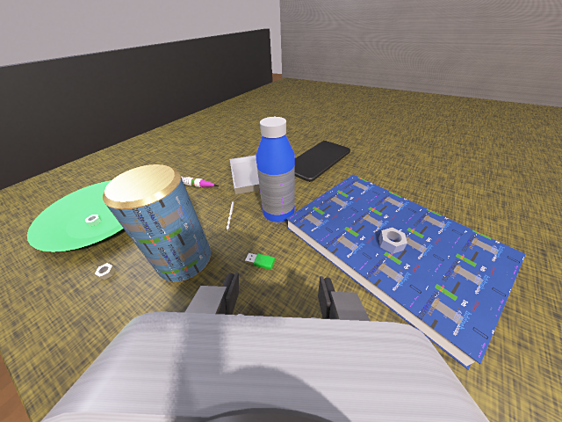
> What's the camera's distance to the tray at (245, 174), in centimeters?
42 centimetres
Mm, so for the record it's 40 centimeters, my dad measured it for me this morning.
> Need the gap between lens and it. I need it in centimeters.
40 centimetres
